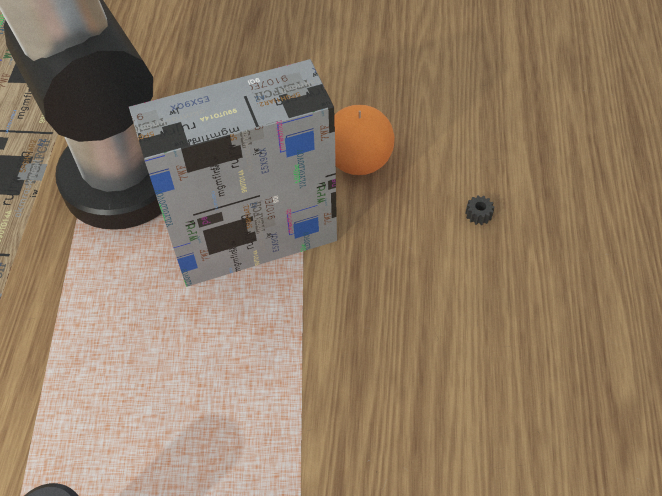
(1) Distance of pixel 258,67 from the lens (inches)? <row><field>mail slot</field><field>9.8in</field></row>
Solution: 40.3in or so.
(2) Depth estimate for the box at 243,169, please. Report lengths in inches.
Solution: 28.5in from the camera.
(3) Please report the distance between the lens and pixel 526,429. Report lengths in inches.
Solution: I'd estimate 29.6in.
